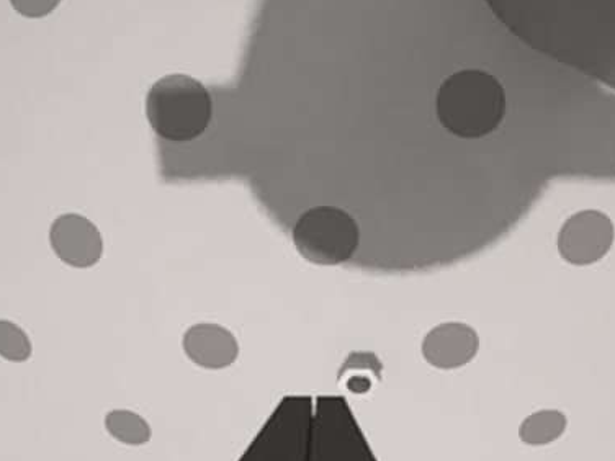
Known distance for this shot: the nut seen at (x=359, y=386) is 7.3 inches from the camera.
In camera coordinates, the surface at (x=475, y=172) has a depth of 6.1 inches.
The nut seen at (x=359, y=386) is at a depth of 7.3 inches.
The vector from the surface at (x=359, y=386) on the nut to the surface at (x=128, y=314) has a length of 3.1 inches.
